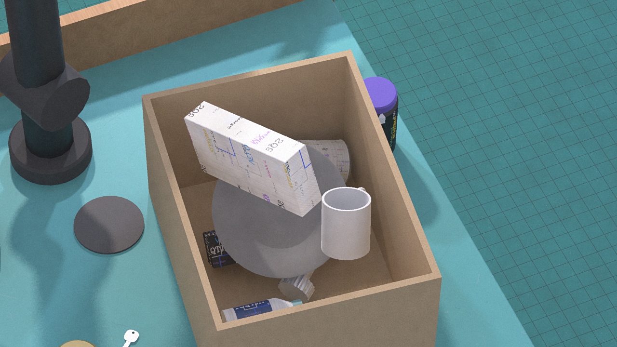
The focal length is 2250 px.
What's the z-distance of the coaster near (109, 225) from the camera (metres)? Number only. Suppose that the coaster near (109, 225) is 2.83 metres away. 2.83
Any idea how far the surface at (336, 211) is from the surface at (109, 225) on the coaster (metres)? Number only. 0.34
